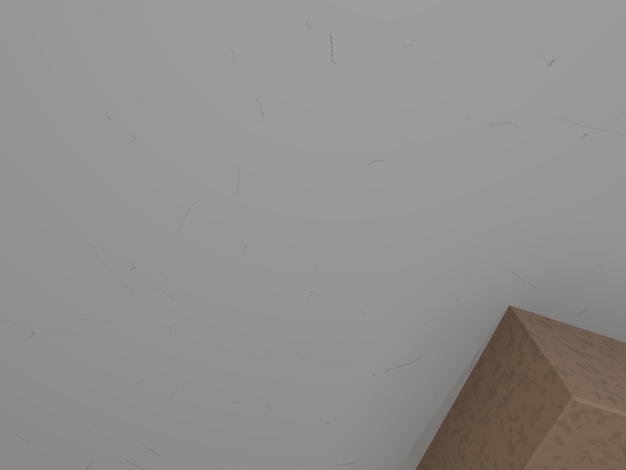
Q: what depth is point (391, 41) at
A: 16.4 centimeters.
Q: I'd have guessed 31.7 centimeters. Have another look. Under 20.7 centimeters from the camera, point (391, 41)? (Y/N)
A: Y.
